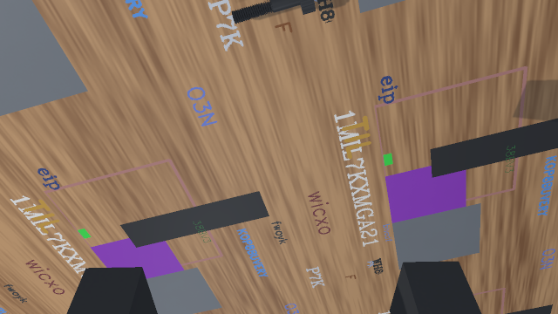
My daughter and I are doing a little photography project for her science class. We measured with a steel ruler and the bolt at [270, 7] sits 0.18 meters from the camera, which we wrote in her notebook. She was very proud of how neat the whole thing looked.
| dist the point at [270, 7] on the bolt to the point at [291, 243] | 0.16 meters |
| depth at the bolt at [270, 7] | 0.18 meters |
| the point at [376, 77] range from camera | 0.21 meters |
